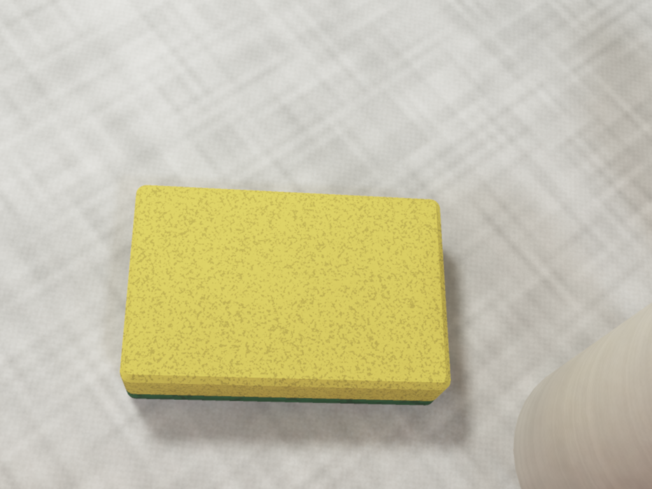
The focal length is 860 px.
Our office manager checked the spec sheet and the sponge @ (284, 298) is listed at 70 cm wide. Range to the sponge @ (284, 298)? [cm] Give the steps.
70 cm can't be right, so I'll go by the picture.
Real size: about 7.0 cm
Opposite edges: (284, 402), (289, 192)
Size in pixels = sqrt((289 - 284)^2 + (402 - 192)^2) = 210 px
Distance = focal length * real size / size in pixels = 860 * 7.0 / 210 = 28.7 cm
